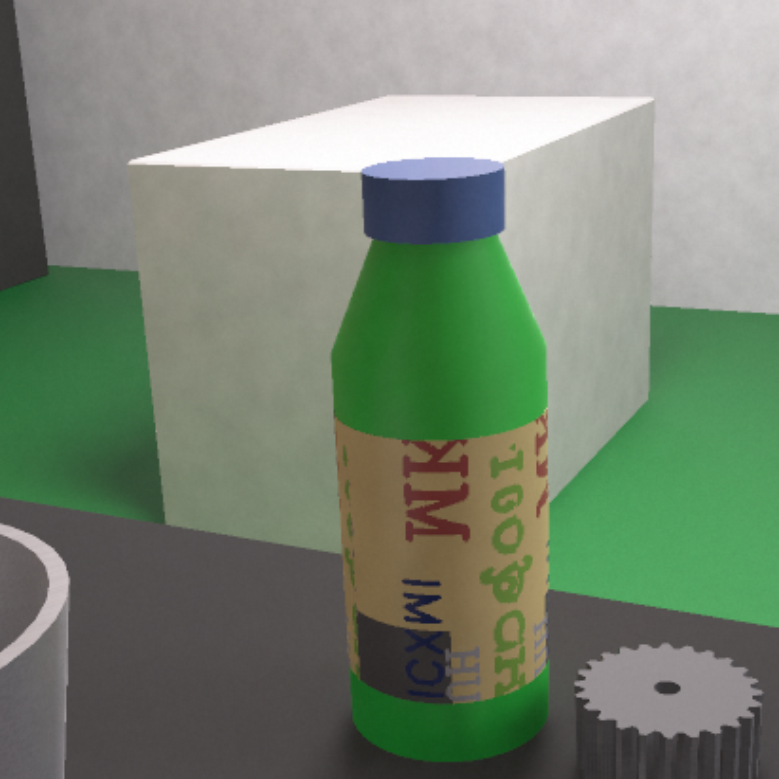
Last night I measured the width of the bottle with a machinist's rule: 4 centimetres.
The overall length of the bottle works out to 12 centimetres.
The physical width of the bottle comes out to 4 centimetres.
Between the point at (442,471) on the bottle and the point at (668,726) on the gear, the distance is 6 centimetres.
